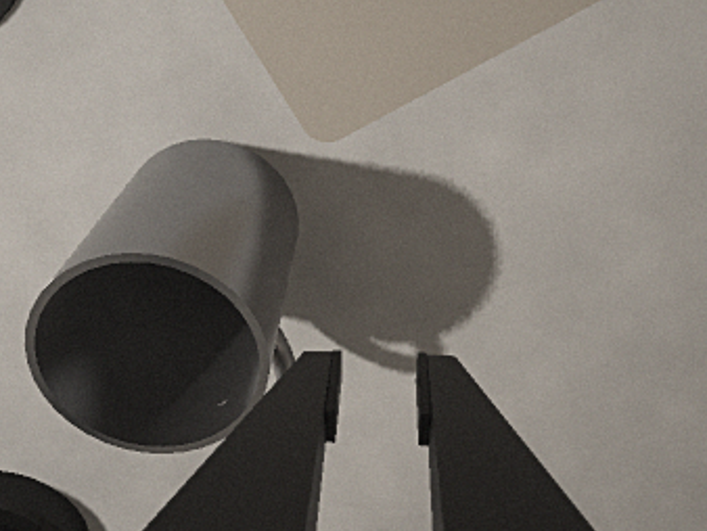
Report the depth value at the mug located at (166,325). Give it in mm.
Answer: Close to 307 mm.
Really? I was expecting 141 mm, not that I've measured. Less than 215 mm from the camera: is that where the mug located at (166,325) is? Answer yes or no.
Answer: no
